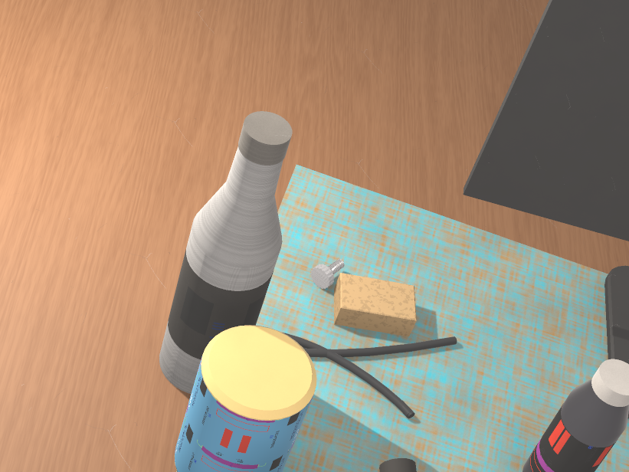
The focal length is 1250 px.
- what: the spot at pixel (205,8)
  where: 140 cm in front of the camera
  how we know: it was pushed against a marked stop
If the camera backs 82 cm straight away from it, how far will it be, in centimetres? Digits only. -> 222
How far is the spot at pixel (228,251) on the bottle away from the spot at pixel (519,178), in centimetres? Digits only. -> 28.9
